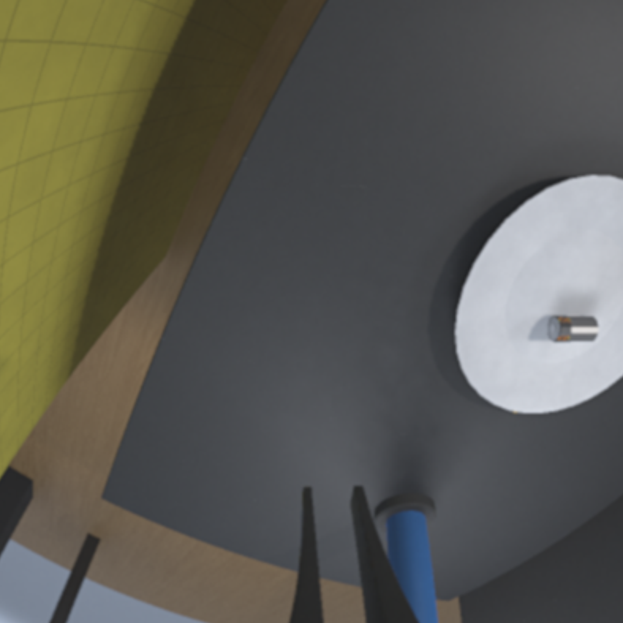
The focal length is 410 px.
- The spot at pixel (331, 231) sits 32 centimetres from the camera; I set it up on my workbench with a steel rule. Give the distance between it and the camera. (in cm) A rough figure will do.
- 32 centimetres
